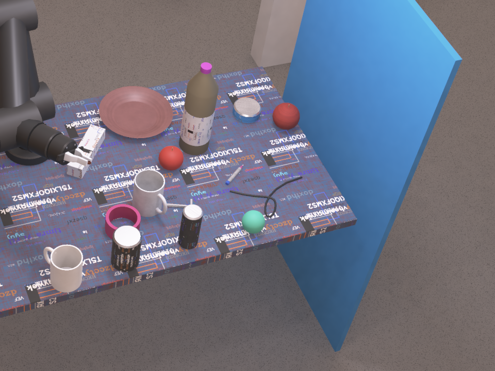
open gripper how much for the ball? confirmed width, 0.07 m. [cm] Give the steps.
Actual span ≈ 7.0 cm (given)
There's nothing to calculate: the width is 7.0 cm.
